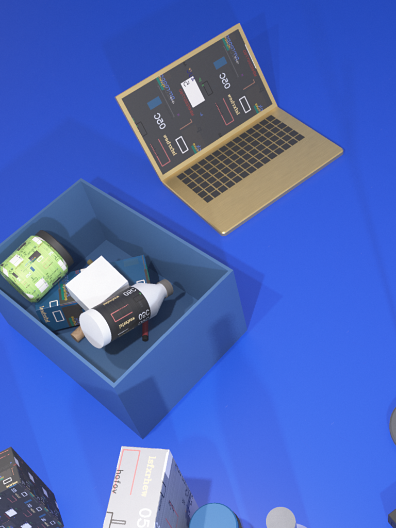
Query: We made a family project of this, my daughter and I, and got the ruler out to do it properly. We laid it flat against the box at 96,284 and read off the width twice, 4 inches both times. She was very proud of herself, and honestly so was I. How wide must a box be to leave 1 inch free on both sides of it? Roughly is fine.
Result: 6 inches.
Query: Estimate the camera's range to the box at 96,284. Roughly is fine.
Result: 55 inches.
